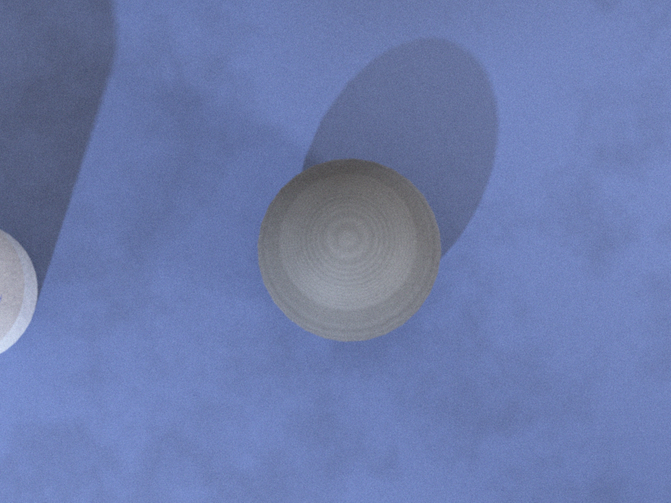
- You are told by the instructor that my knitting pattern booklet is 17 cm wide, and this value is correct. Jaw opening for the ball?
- I'd estimate 5.2 cm.
